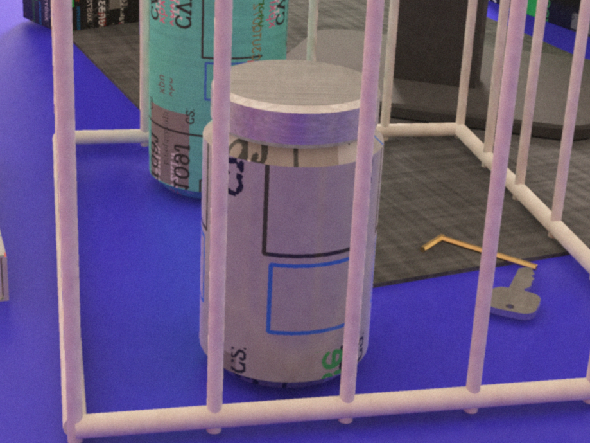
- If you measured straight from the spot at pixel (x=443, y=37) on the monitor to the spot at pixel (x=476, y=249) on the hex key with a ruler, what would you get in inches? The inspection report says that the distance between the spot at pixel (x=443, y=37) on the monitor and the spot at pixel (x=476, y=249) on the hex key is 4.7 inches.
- No need to estimate: it's 4.7 inches.
